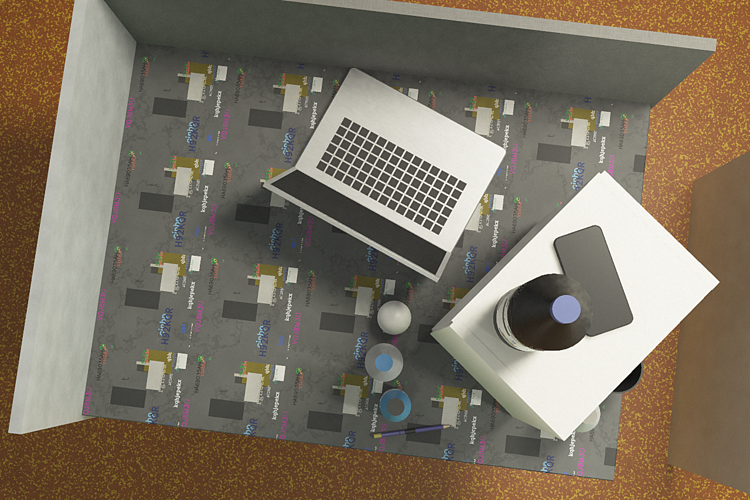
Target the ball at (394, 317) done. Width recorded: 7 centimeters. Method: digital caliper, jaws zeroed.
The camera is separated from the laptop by 229.7 centimeters.
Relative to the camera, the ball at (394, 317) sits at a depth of 220.8 centimeters.
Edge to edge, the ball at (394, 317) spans 7 centimeters.
